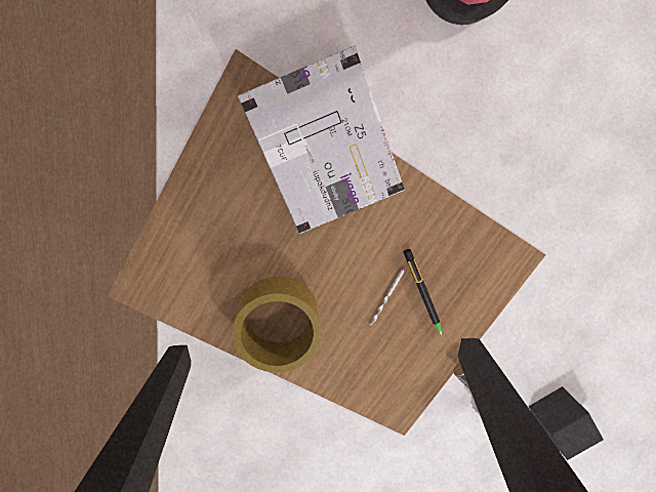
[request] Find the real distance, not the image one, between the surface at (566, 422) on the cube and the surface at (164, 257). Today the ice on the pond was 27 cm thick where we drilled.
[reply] roughly 51.6 cm
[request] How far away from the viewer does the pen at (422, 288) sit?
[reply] roughly 46.3 cm
